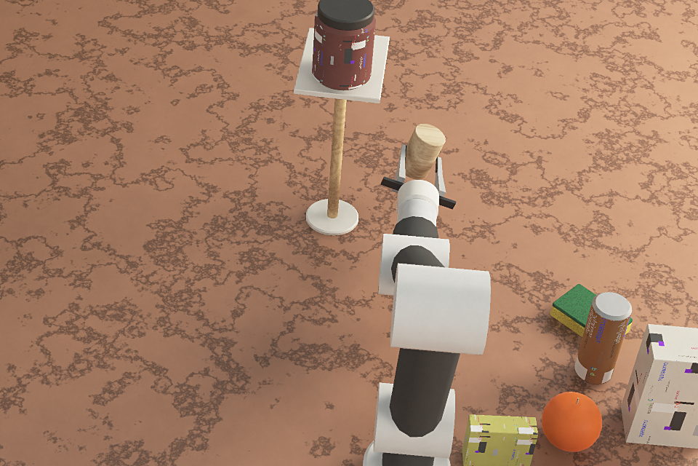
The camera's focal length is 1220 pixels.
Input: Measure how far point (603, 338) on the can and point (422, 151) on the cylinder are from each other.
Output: It comes to 0.41 m.
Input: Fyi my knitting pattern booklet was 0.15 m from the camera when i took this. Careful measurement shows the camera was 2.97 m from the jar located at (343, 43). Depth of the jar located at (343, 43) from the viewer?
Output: That's given as 2.97 m.
